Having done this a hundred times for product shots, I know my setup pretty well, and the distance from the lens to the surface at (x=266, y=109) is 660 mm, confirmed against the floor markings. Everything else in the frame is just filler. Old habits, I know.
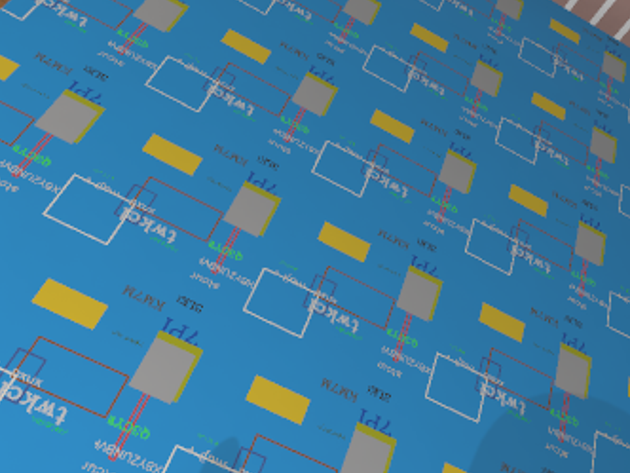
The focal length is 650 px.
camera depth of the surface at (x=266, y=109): 660 mm
